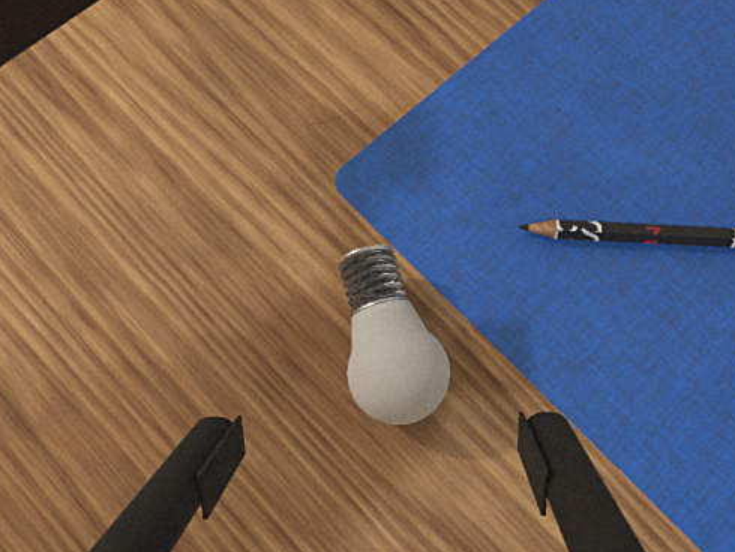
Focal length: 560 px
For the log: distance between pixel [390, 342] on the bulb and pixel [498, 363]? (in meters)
About 0.065 m

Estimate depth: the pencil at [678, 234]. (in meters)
About 0.262 m

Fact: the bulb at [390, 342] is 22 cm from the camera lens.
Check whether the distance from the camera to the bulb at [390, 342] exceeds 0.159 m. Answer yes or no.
Yes

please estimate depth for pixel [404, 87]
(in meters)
About 0.308 m

